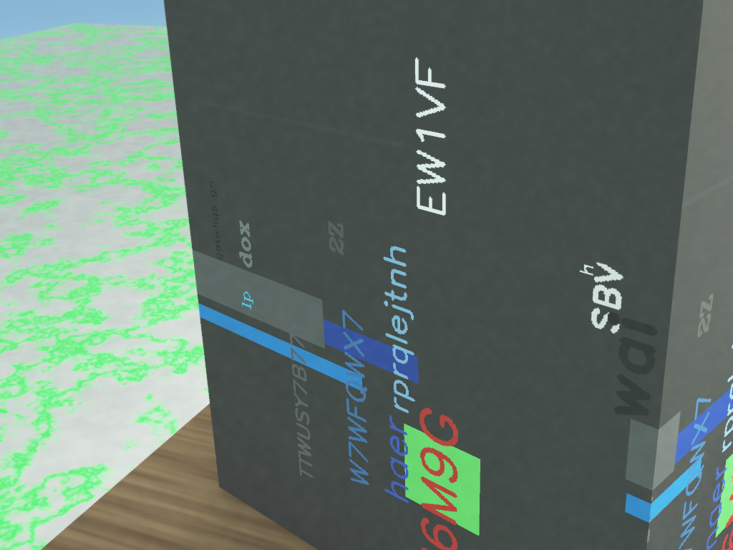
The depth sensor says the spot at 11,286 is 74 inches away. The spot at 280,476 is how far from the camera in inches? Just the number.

11.1

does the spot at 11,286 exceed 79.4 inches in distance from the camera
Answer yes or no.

no

